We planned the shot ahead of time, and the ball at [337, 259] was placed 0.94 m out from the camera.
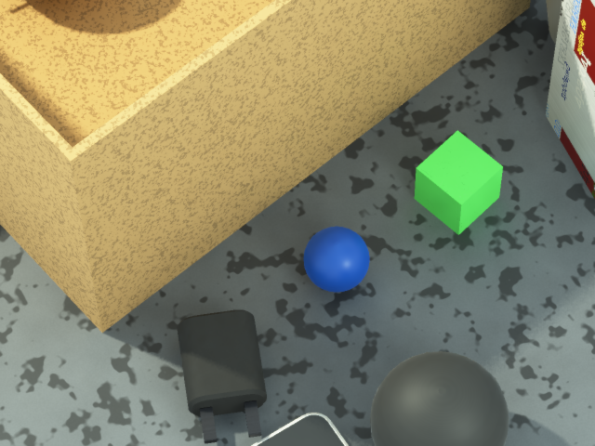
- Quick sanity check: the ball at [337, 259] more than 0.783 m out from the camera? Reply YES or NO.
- YES.
